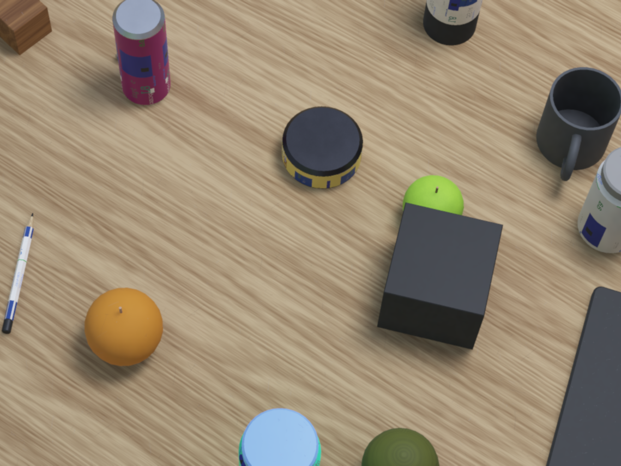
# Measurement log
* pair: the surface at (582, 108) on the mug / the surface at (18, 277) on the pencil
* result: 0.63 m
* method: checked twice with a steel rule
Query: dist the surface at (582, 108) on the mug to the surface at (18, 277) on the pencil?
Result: 0.63 m.
